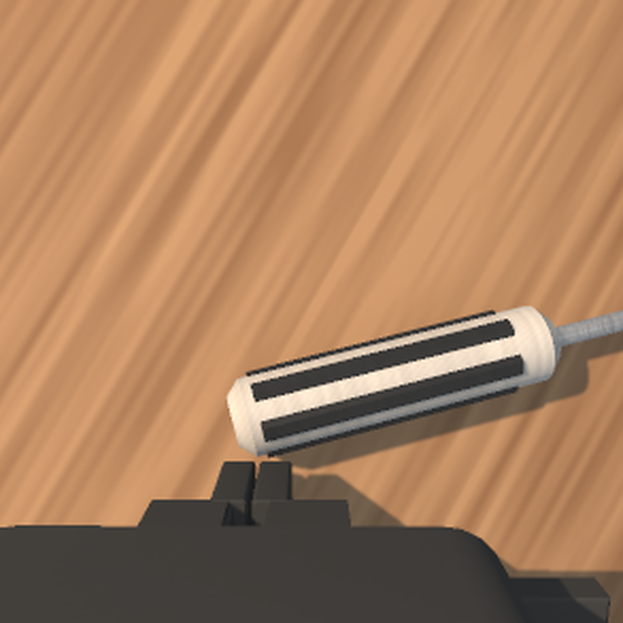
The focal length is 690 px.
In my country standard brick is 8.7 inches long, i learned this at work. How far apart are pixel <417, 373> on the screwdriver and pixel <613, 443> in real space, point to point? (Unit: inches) Approximately 2.2 inches
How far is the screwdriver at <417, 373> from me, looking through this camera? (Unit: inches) Approximately 5.3 inches
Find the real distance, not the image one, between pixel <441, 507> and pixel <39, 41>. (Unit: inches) Approximately 5.1 inches
